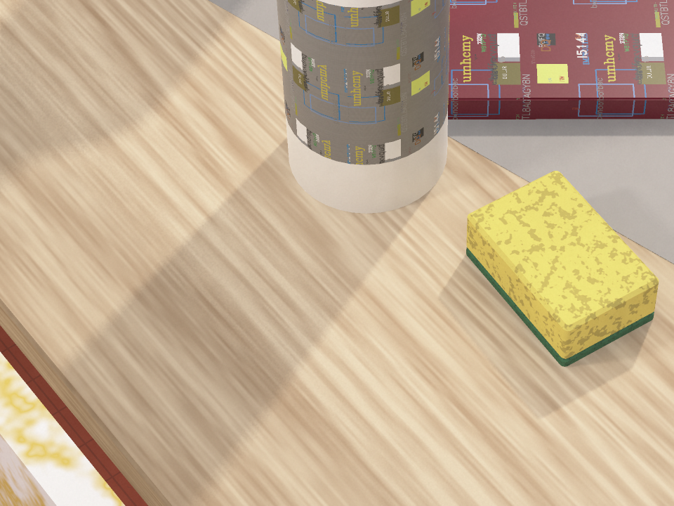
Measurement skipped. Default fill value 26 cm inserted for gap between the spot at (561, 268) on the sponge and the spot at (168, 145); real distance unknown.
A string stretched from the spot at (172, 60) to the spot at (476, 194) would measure 20 cm.
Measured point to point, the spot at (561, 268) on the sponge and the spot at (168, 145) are 24 cm apart.
